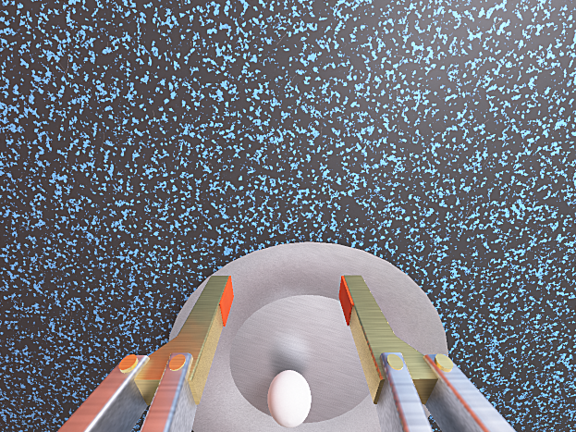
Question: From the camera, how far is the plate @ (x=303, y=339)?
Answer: 206 mm.

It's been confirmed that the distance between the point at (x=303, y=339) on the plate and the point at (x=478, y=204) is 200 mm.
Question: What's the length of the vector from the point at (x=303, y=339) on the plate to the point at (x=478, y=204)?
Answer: 200 mm.

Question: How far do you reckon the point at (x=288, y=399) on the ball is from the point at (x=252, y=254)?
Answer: 127 mm.

